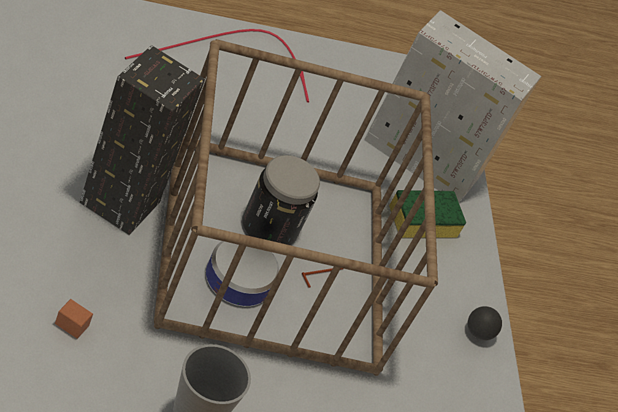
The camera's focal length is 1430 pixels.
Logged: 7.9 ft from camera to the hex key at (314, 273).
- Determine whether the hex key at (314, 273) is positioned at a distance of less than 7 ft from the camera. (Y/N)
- N.
